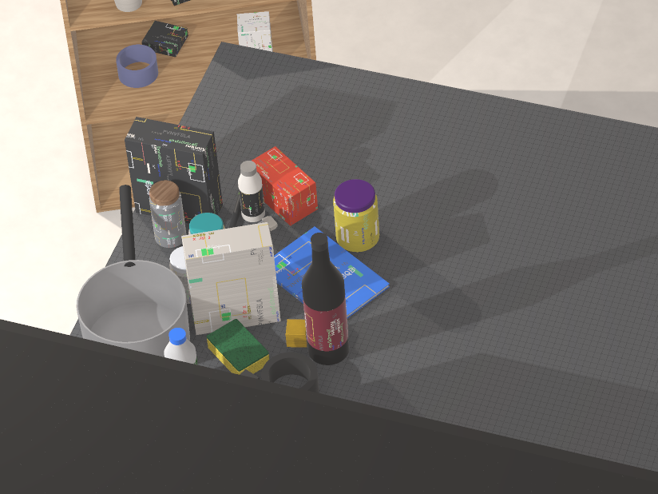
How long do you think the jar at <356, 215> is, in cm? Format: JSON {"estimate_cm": 14}
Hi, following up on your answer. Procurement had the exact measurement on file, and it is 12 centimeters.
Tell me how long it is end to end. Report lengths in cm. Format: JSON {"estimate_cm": 12}
